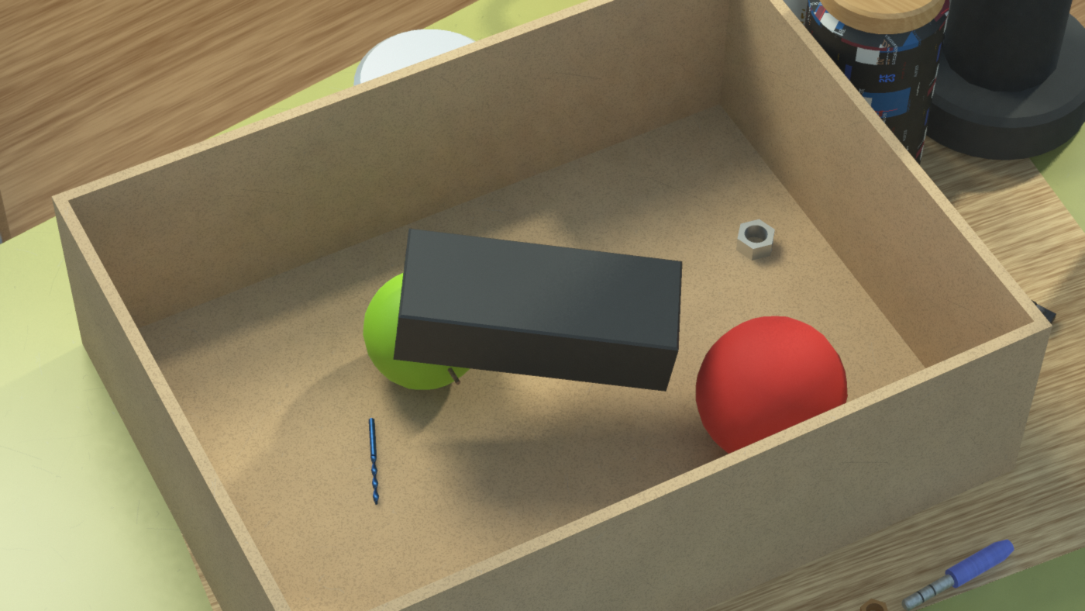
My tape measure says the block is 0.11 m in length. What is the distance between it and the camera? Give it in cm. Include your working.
True span ~ 11.0 cm (given)
Edges: (400, 293), (679, 326)
Apparent span = sqrt((679 - 400)**2 + (326 - 293)**2) = 281 px
Focal length ~ 2560 px
Depth = focal length * true span / apparent span = 2560 * 11.0 / 281 = 100.2 cm
